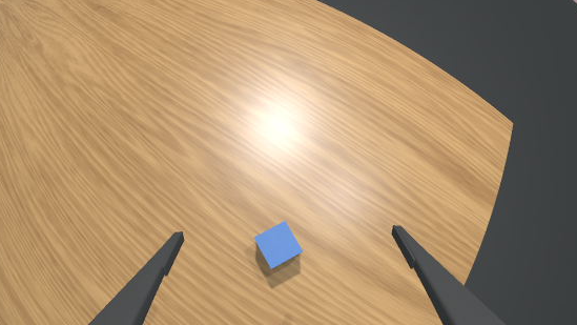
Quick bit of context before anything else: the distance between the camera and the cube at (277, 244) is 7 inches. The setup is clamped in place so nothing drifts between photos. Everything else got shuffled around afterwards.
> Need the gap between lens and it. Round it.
7 inches
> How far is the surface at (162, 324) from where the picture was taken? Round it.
7 inches
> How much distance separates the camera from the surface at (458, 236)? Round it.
8 inches
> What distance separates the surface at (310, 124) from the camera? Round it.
9 inches
